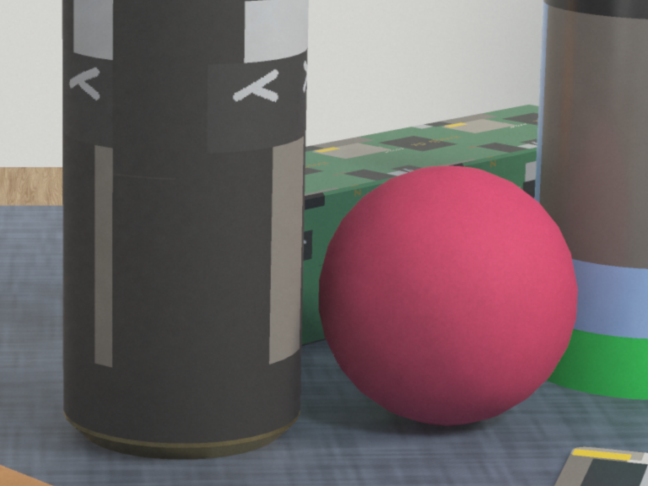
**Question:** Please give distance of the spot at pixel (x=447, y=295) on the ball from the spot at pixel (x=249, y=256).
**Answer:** 4 centimetres

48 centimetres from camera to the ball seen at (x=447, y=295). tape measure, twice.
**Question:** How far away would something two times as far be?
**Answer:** 96 centimetres

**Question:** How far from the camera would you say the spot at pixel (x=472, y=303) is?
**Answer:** 48 centimetres

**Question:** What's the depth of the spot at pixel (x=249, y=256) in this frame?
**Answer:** 47 centimetres

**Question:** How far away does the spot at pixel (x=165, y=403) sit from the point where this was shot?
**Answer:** 48 centimetres

